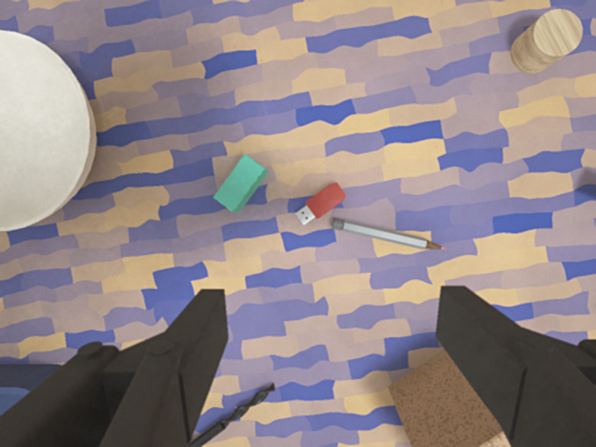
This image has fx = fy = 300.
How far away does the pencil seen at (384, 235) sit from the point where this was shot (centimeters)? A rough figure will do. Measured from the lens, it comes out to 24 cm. 24
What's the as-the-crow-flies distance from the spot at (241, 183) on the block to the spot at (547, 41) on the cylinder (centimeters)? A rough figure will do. 24
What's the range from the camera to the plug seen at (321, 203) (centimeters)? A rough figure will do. 24
